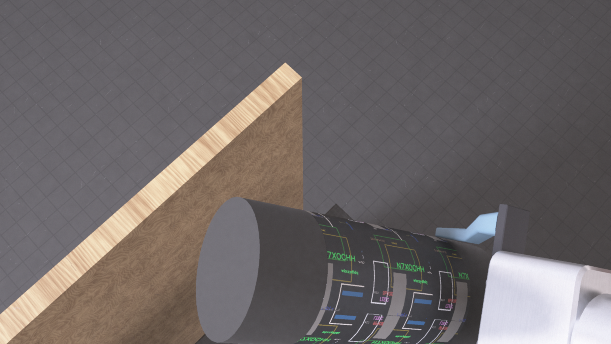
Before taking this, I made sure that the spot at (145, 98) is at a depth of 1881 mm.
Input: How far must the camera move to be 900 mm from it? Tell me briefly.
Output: It works out to 981 mm.
